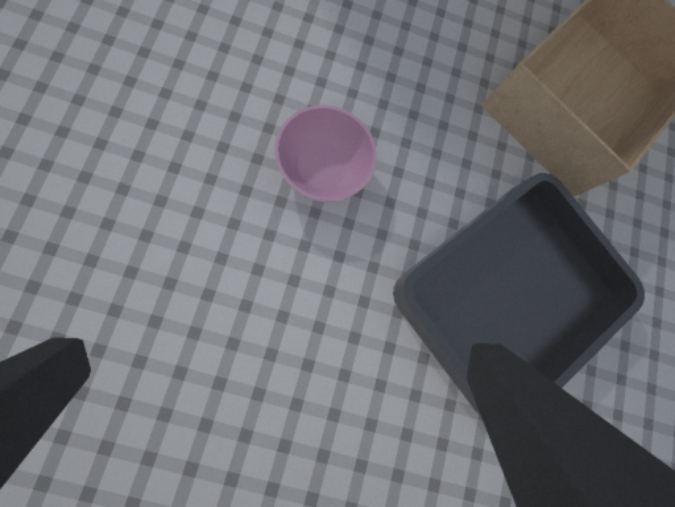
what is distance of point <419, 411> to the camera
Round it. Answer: About 32 cm.
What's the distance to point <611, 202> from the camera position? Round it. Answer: About 39 cm.
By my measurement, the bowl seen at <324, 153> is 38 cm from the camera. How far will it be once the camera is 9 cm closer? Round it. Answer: 29 cm.
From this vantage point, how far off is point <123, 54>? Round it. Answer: About 37 cm.
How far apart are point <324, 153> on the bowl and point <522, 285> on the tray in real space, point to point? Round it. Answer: About 24 cm.
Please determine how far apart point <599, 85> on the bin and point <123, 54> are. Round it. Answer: About 53 cm.
